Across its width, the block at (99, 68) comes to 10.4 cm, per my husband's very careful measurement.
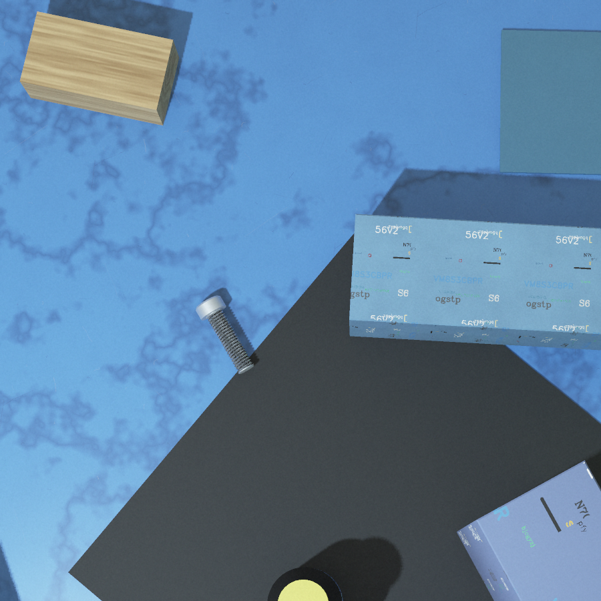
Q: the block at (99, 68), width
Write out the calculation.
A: True size ≈ 10.4 cm, as given
So the width is 10.4 cm.
